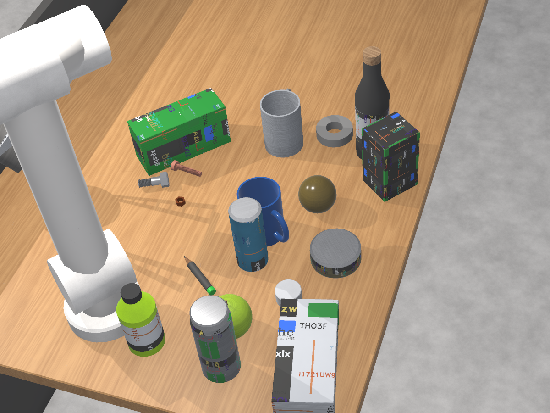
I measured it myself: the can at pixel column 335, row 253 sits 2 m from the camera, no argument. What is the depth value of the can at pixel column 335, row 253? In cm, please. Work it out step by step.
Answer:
Distance from the camera = 200.0 cm (as stated)
There's nothing to calculate: the depth is 200.0 cm.
